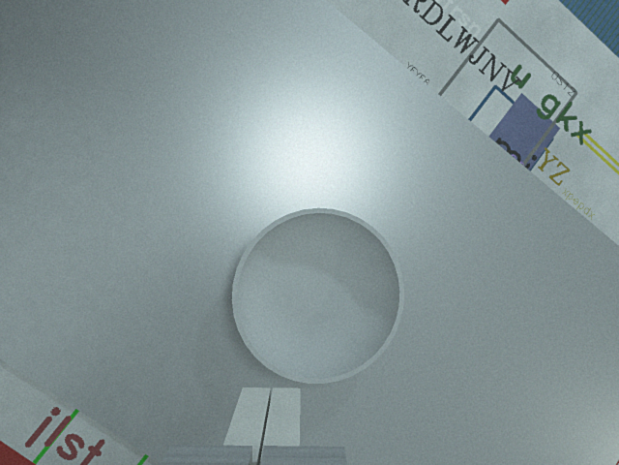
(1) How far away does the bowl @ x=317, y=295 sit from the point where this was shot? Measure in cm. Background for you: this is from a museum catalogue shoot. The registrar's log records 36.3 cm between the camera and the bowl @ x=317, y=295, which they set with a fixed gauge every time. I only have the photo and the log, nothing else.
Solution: 36.3 cm
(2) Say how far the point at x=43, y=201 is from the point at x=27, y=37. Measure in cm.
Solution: 12.8 cm
